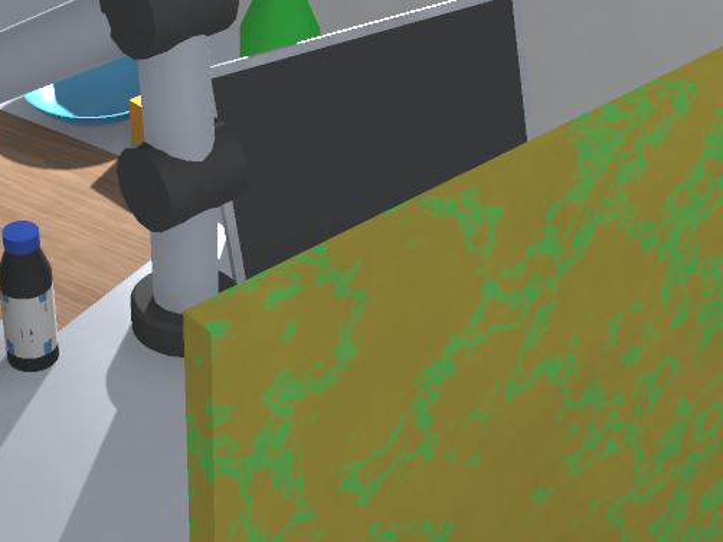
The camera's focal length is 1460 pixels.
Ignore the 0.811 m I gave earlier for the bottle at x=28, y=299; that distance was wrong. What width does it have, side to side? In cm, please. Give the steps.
Depth ≈ 120.8 cm
Endpoints: (0, 298), (53, 293)
Span in the image = √((53 - 0)² + (298 - 293)²) = 53 px
Actual span = depth · span in the image / focal length = 120.8 · 53 / 1460 = 4.4 cm
